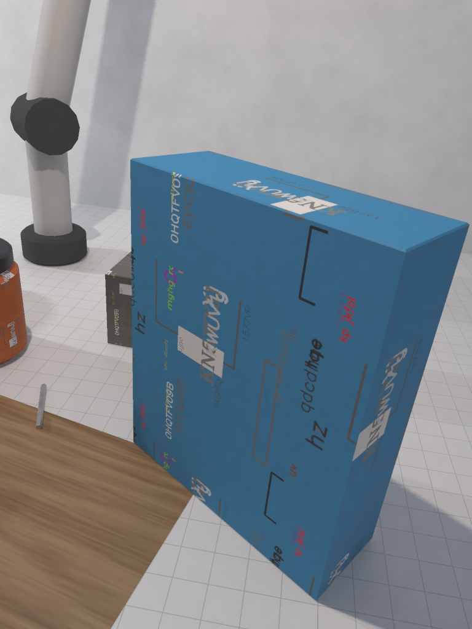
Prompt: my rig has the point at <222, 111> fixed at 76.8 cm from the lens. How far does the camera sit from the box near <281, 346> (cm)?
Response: 23.9 cm

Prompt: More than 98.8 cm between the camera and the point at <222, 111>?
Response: No

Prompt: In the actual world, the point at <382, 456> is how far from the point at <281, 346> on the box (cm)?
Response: 8.3 cm

